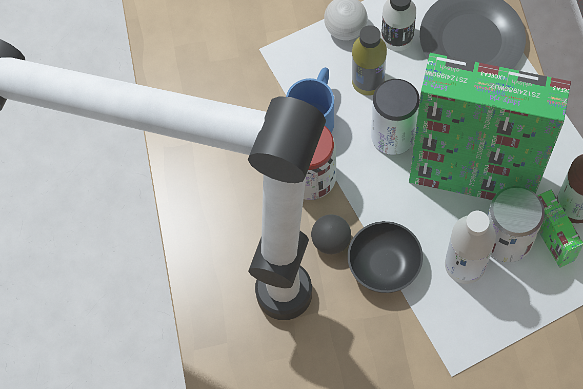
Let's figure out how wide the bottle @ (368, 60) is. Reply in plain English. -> The true width of the bottle @ (368, 60) is 0.05 m.
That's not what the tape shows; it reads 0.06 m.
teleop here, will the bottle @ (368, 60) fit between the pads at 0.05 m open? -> no
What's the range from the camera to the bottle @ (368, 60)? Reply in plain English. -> The bottle @ (368, 60) sits 2.08 m from the camera.
